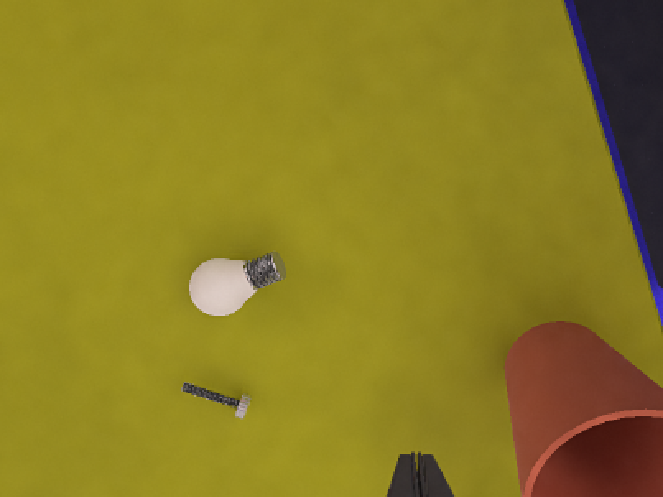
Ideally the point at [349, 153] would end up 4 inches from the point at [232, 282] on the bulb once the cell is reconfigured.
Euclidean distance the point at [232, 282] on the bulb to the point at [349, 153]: 3.6 inches.
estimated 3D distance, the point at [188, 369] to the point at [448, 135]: 8.2 inches.
